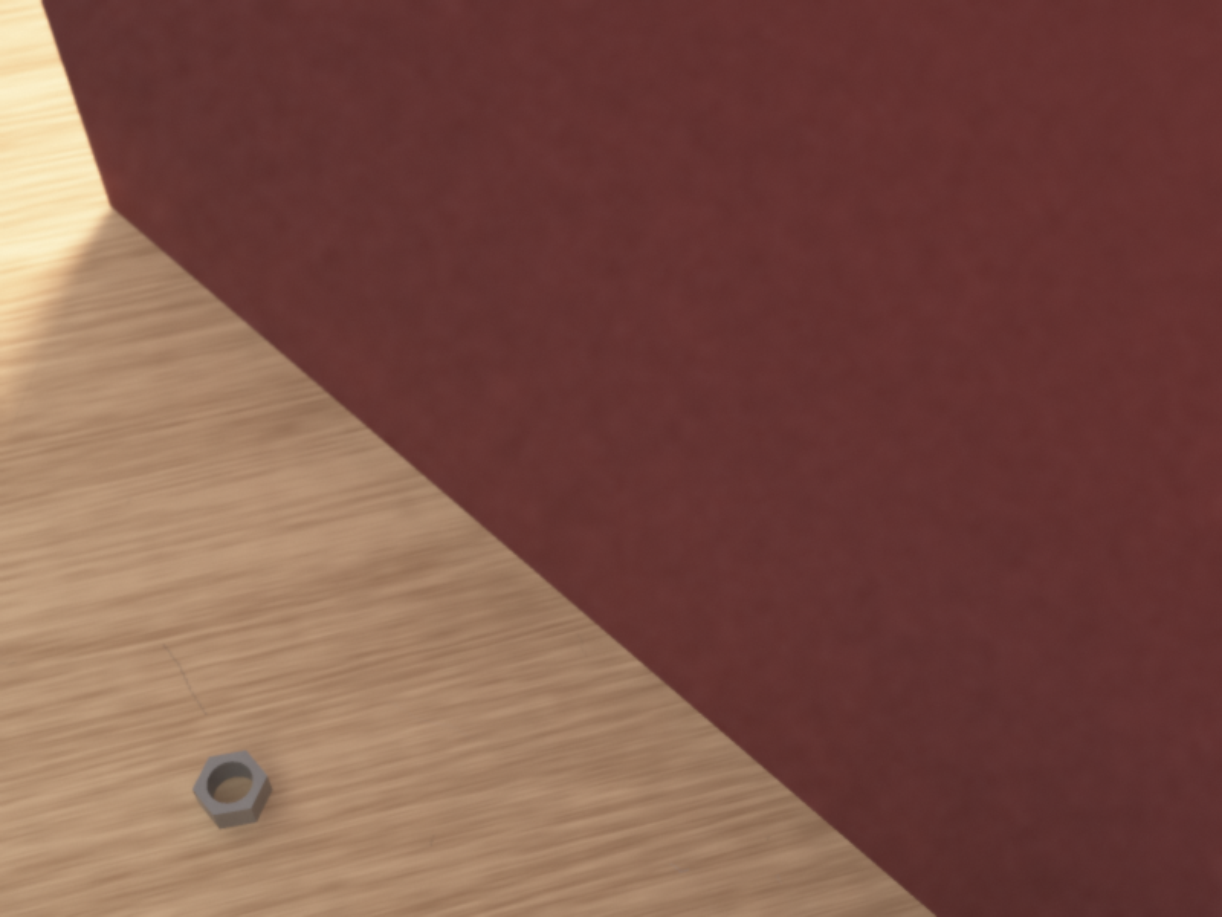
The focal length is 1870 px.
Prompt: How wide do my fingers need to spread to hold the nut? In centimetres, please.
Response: Edge to edge, the nut spans 1 cm.

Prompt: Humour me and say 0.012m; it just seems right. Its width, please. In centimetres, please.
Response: The physical width of the nut comes out to 1 cm.

